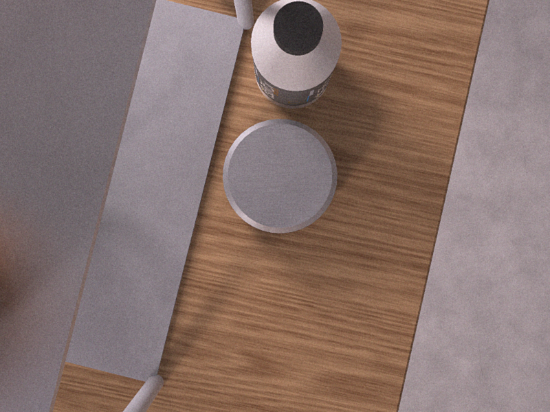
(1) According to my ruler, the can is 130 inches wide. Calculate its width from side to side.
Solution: I think there's been a mix-up: it looks like 3.3 inches, not 130 inches.
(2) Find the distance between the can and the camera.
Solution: 21.4 inches
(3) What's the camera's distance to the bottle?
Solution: 17.5 inches
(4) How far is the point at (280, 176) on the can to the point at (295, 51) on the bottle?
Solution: 4.8 inches
